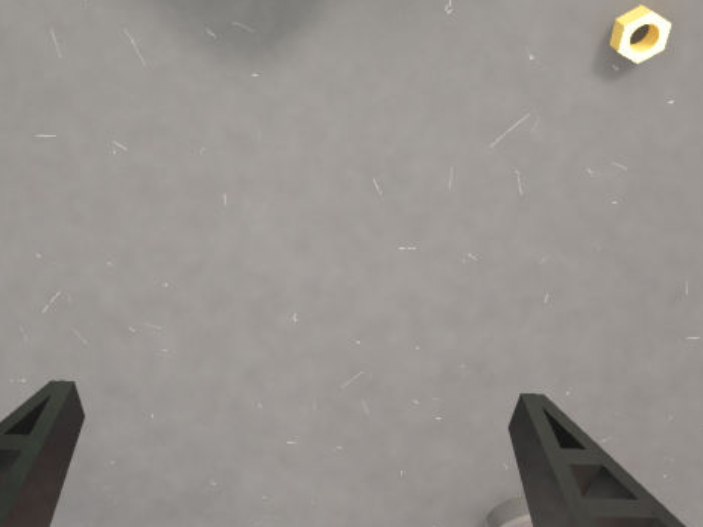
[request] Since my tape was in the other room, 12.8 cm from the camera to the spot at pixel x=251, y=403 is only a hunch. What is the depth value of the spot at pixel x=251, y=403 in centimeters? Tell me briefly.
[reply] Maybe 42.6cm.
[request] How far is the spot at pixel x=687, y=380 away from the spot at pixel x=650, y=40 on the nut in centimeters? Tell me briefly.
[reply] Just about 25.7cm.
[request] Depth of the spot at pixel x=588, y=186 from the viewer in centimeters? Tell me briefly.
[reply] Roughly 32cm from the viewpoint.
